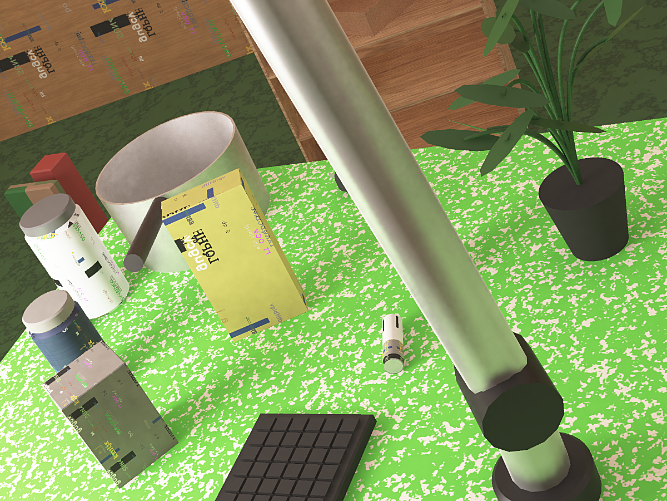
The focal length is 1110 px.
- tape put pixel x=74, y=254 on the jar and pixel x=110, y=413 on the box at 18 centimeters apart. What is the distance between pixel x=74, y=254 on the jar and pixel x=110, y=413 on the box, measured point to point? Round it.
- 18 centimeters
